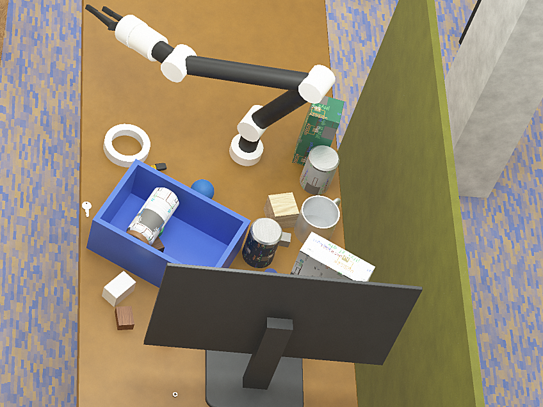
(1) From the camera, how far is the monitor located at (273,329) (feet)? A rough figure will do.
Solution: Approximately 12 feet.
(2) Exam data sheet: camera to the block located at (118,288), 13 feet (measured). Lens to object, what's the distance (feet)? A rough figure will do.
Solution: 13 feet from the camera.
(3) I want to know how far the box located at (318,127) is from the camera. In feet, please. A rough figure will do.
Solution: The camera is 14 feet from the box located at (318,127).
